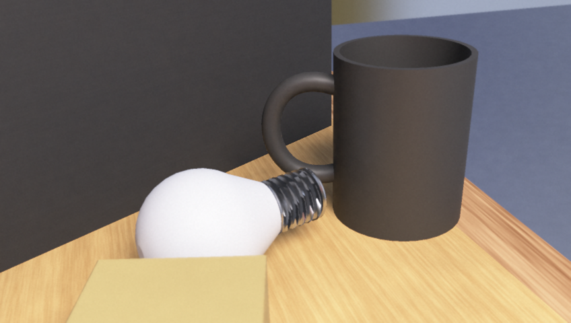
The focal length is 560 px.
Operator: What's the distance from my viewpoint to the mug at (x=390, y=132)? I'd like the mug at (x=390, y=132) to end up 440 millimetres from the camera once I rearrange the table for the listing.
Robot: 254 millimetres
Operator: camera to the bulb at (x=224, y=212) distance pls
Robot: 217 millimetres
